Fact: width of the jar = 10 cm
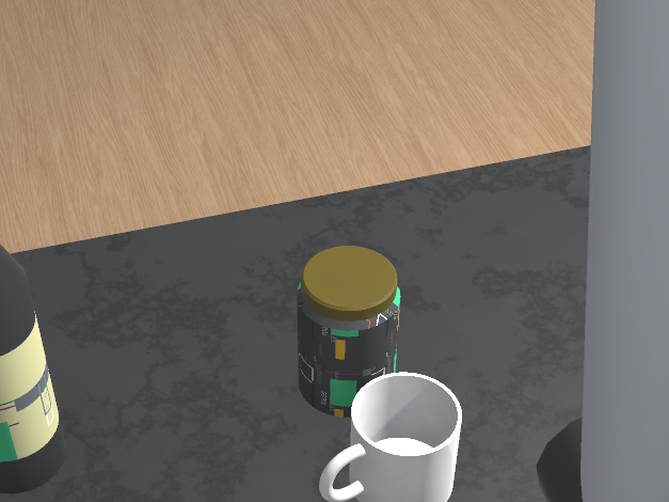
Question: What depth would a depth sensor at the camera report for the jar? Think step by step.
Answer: True size ~ 10.0 cm (from the question)
Edges: (298, 331), (397, 331)
Size in pixels = 397 - 298 = 99 px
Focal length ~ 1170 px
Distance from the camera = focal length * true size / size in pixels = 1170 * 10.0 / 99 = 118.2 cm
